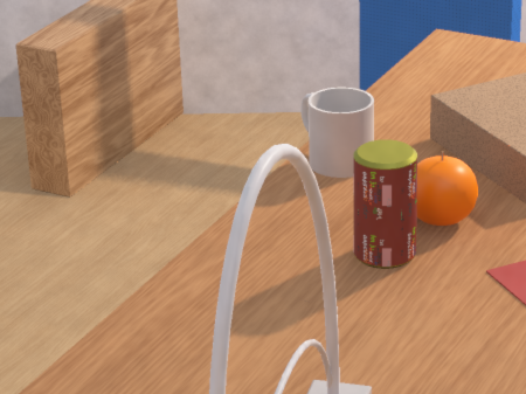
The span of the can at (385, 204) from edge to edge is 6 centimeters.
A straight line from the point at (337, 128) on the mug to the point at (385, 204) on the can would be 23 centimeters long.
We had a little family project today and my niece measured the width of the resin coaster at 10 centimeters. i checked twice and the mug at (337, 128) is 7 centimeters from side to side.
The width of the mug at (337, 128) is 7 centimeters.
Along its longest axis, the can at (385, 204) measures 13 centimeters.
